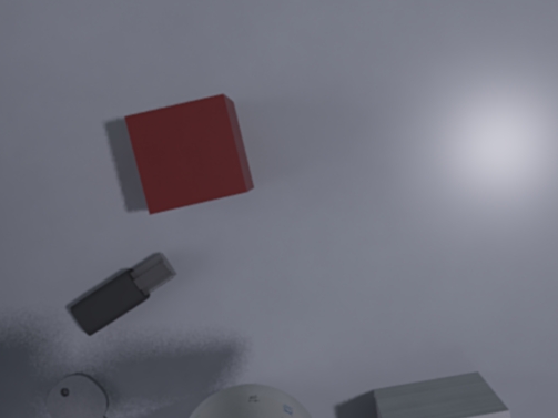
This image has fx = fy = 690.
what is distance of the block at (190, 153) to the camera ~262mm.
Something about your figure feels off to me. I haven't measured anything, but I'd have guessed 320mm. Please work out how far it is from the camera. ~262mm.
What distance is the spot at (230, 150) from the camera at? ~261mm.
